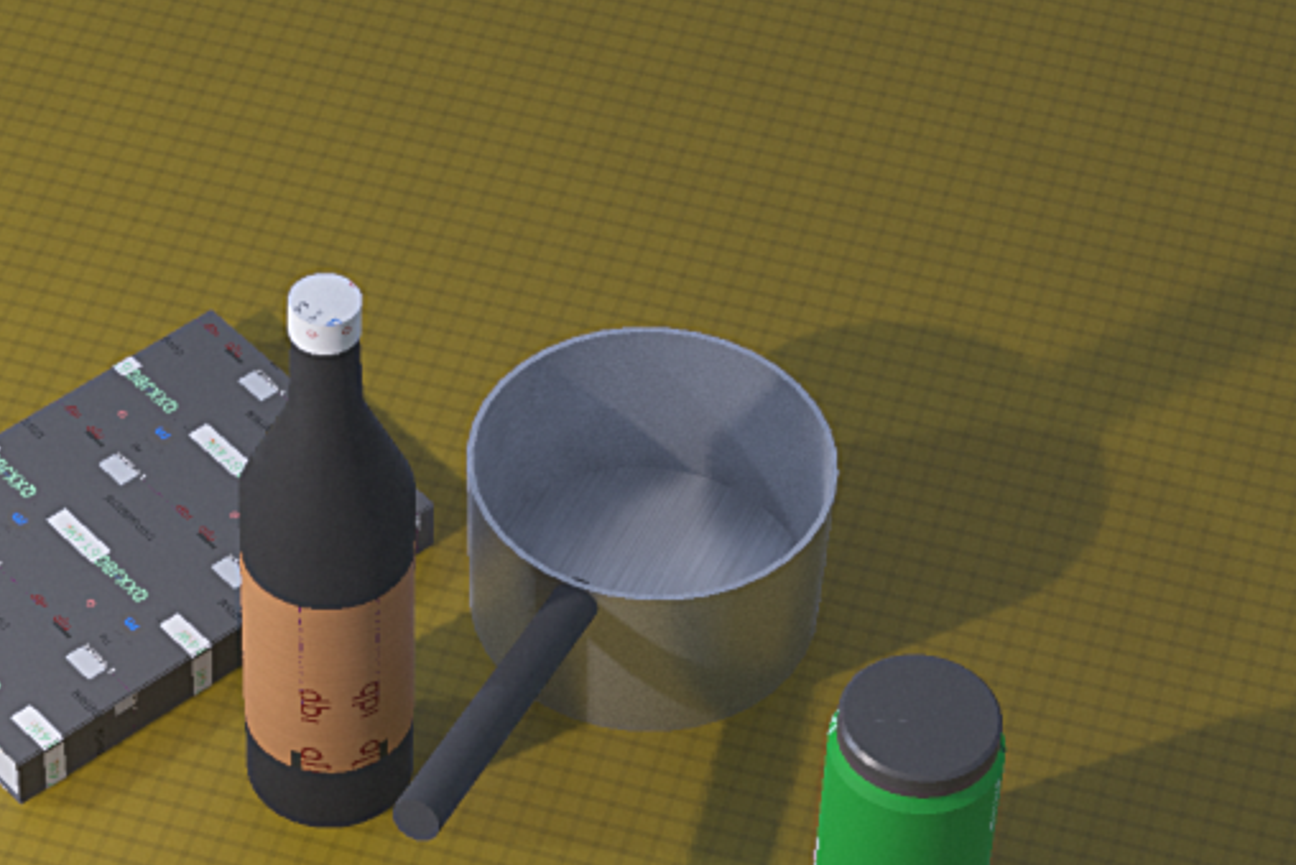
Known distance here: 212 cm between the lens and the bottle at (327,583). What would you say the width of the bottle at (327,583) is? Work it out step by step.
Depth ≈ 212.0 cm (as stated)
Edges: (241, 551), (414, 551)
Span in pixels = 414 − 241 = 173 px
Focal length ≈ 4840 px
Actual span = depth × span in pixels ÷ focal length = 212.0 × 173 ÷ 4840 = 7.6 cm
